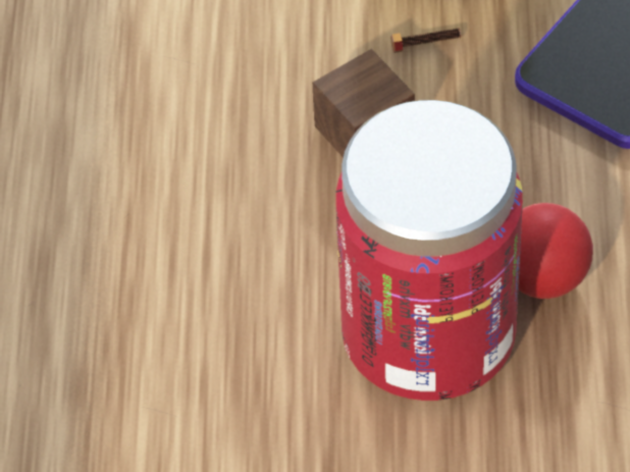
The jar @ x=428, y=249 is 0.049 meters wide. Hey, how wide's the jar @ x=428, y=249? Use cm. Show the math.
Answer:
Physical size = 4.9 cm (from the question)
There's nothing to calculate: the width is 4.9 cm.
